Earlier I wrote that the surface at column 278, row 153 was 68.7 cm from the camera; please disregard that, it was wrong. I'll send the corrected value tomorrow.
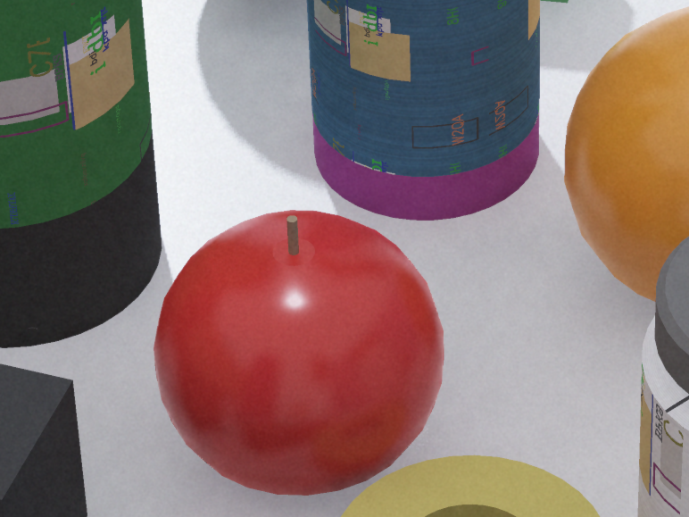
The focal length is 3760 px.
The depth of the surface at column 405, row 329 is 88.1 cm.
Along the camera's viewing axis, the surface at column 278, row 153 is 101.2 cm out.
